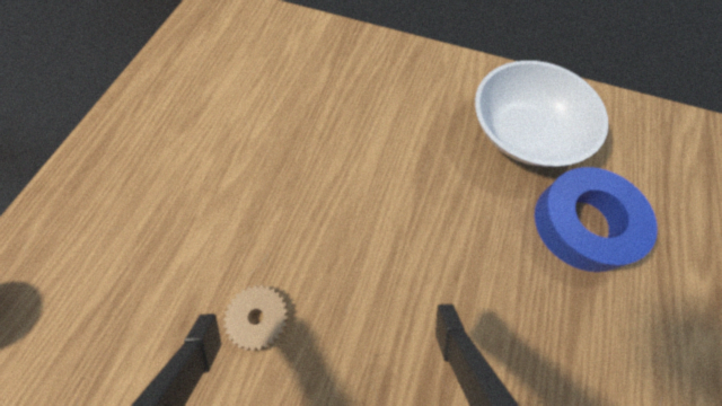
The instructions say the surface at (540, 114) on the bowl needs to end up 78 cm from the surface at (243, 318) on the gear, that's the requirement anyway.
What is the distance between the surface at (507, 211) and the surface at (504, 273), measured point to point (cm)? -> 4.3 cm
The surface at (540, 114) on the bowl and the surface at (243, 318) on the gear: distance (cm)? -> 25.1 cm
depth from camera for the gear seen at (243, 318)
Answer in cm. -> 20.1 cm
